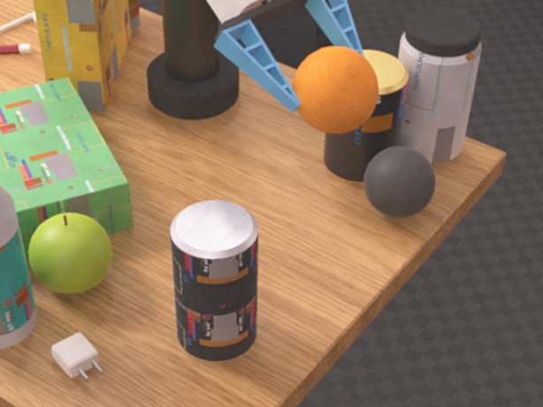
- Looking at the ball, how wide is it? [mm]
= 65
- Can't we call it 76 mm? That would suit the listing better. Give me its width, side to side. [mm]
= 65
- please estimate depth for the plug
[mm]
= 785
